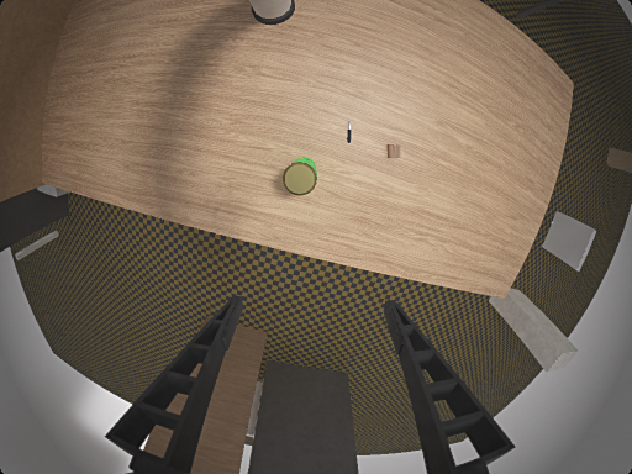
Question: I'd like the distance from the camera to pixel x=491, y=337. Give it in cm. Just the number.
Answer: 193.6

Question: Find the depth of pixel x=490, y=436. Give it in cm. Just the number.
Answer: 4.5

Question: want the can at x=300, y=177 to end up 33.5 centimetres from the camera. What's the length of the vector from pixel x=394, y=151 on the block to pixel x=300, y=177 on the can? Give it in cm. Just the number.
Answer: 22

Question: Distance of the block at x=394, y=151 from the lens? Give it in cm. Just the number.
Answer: 45.4

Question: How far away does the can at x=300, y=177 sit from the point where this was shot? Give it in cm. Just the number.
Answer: 36

